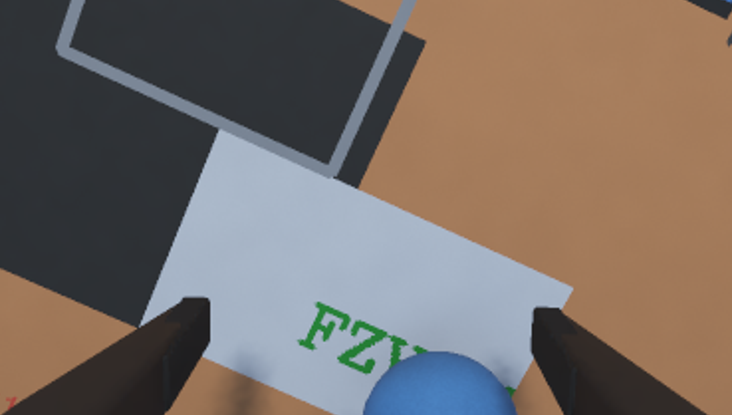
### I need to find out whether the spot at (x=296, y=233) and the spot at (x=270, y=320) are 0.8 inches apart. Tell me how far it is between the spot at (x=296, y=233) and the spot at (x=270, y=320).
1 inch.

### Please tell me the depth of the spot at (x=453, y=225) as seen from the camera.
7 inches.

